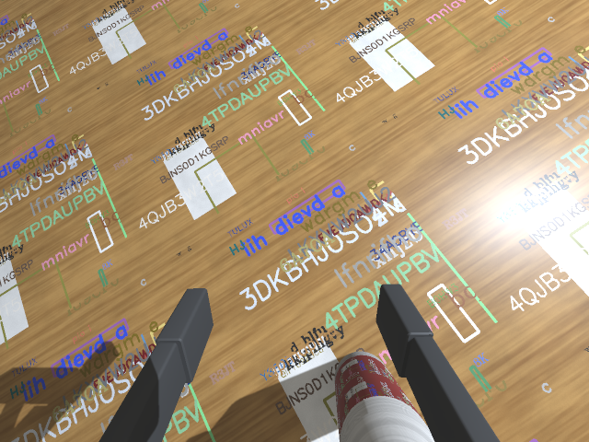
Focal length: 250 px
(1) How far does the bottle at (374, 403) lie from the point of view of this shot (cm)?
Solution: 16.3 cm
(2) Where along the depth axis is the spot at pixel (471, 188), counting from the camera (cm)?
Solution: 30.7 cm
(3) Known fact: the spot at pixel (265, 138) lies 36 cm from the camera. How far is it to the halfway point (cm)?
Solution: 18 cm
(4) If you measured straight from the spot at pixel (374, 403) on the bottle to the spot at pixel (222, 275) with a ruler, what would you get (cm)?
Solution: 22 cm
